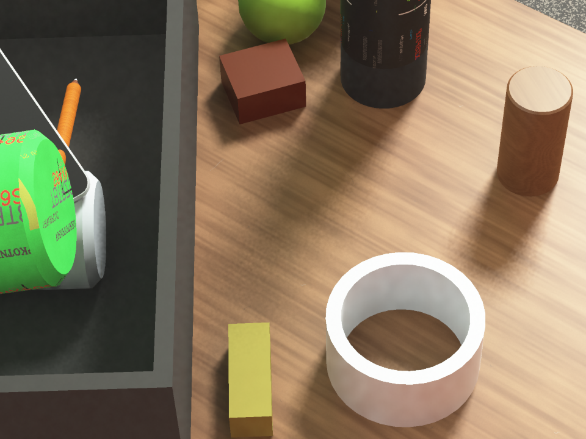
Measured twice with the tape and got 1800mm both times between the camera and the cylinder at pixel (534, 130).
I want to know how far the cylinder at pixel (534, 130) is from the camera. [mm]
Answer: 1800mm
